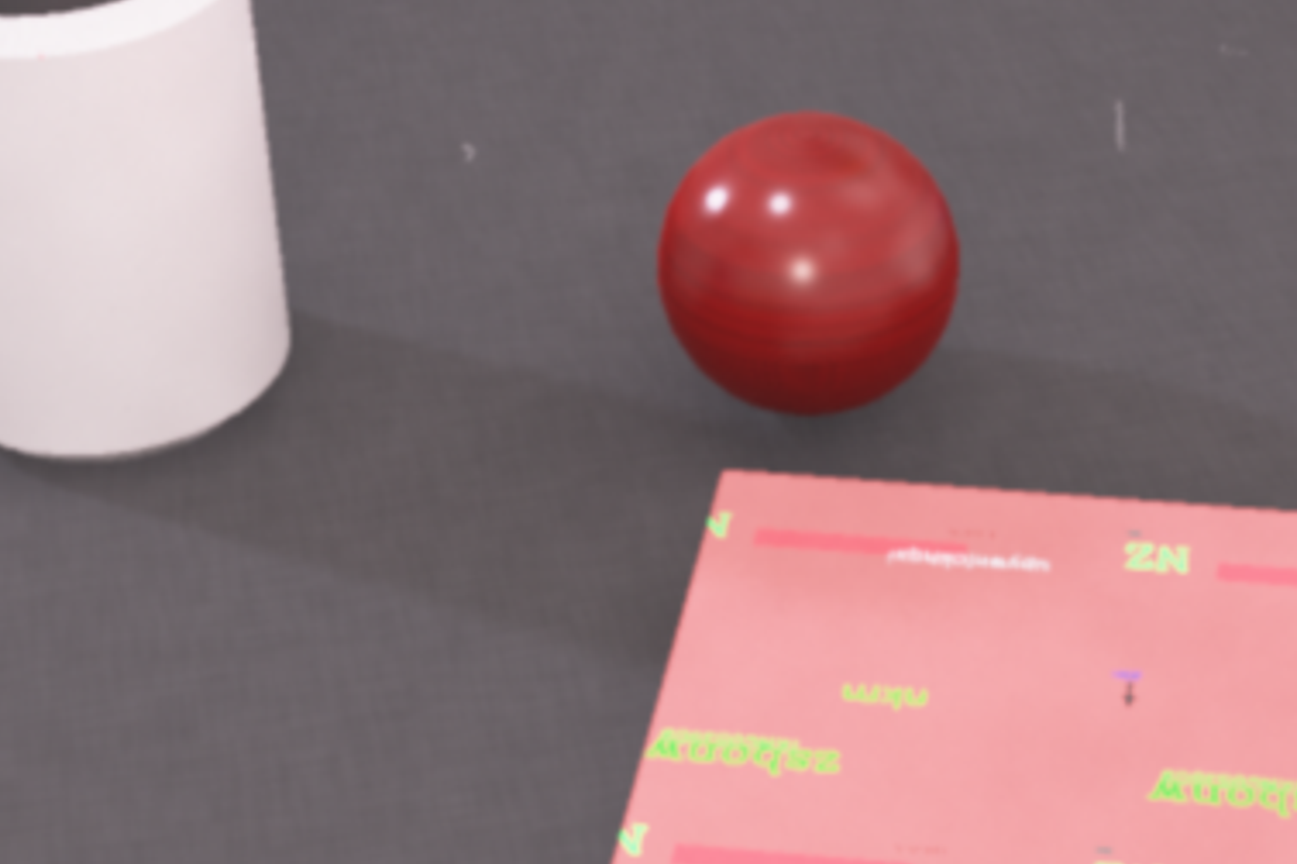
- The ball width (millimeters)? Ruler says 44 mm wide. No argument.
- 44 mm
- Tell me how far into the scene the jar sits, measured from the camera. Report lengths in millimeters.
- 446 mm
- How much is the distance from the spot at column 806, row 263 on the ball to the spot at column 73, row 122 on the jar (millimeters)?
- 104 mm
